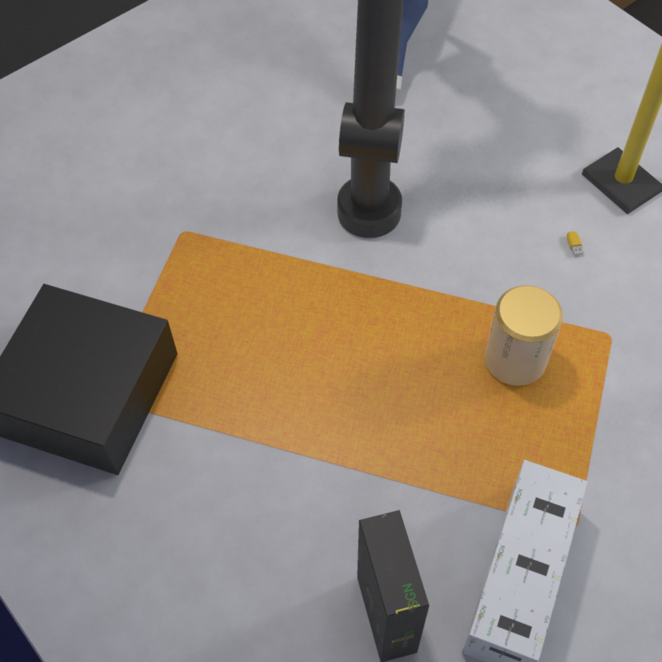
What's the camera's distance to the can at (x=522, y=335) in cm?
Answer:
About 107.1 centimetres
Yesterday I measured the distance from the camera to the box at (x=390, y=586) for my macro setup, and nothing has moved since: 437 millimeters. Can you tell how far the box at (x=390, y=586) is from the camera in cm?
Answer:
43.7 centimetres
